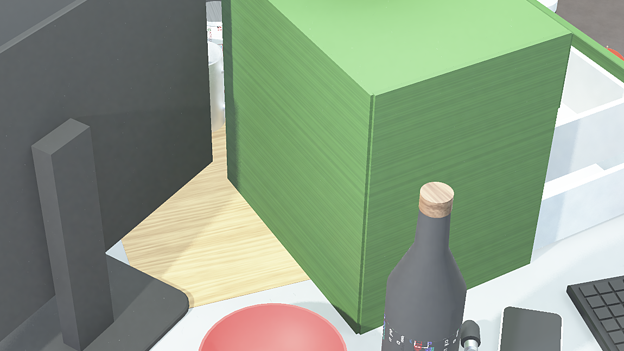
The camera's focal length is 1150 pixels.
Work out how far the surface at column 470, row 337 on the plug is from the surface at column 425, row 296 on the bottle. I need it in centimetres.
23.3 cm
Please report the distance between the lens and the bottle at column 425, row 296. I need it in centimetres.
105.7 cm
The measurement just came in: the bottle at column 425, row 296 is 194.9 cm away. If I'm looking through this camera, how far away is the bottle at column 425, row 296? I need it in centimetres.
194.9 cm
